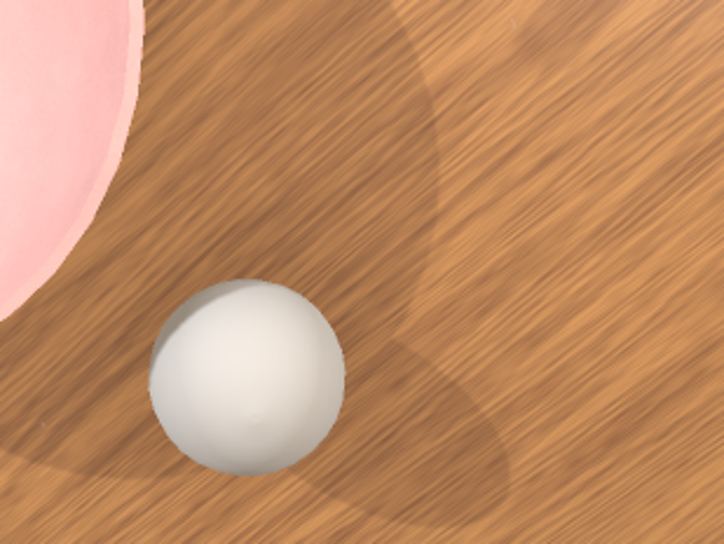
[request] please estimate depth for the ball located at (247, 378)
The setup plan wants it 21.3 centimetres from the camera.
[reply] 19.6 centimetres from the camera.
